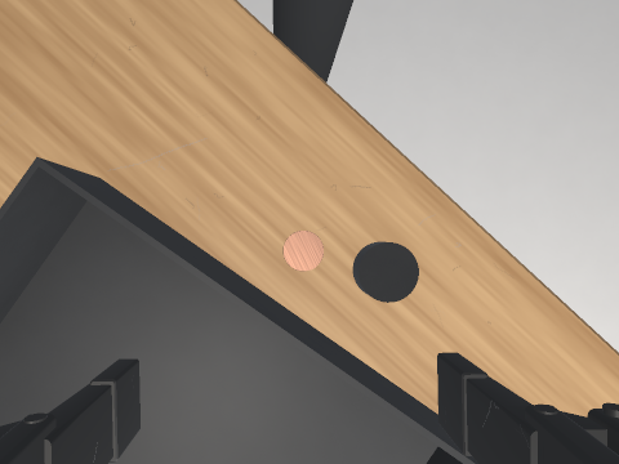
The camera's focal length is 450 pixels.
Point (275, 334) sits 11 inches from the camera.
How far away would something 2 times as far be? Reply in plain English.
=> That comes to 22 inches.
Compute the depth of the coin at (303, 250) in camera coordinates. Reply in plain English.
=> The depth is 11.1 inches.
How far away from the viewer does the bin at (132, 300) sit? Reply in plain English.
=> 10.7 inches.
